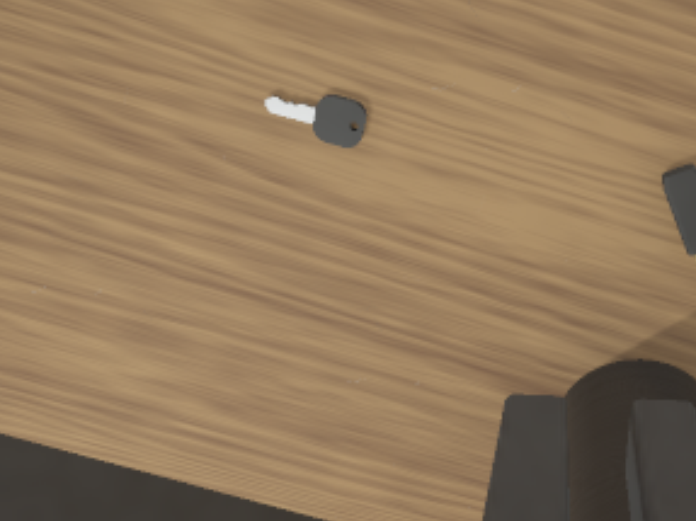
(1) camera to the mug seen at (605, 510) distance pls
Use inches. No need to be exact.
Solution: 12
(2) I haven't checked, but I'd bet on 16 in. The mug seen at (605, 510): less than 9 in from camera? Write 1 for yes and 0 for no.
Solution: 0
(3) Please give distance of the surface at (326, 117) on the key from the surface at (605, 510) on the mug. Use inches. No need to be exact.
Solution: 8
